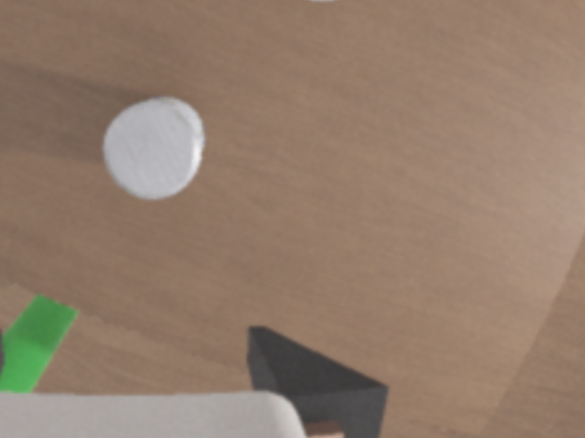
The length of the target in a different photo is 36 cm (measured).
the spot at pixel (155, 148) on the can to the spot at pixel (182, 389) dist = 121.8 cm.
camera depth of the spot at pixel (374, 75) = 53.9 cm.
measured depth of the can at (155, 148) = 42.2 cm.
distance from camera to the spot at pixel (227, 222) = 55.6 cm.
